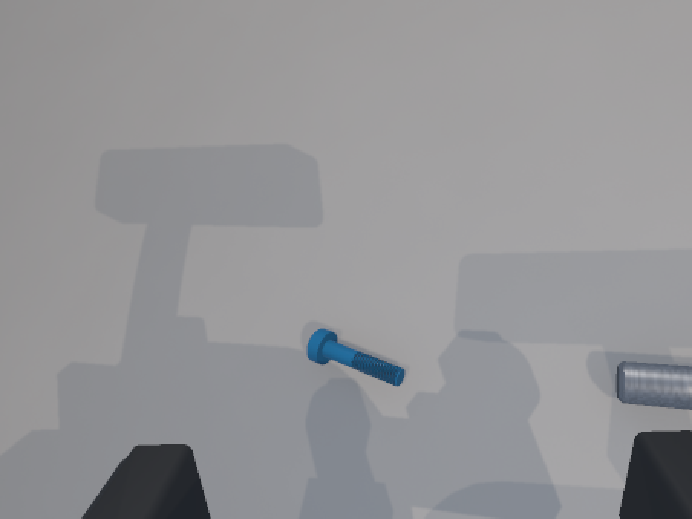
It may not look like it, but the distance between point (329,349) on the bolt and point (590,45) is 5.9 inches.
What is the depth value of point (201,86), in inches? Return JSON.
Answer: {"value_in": 10.4}
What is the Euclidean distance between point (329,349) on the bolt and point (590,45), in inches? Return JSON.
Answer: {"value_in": 5.9}
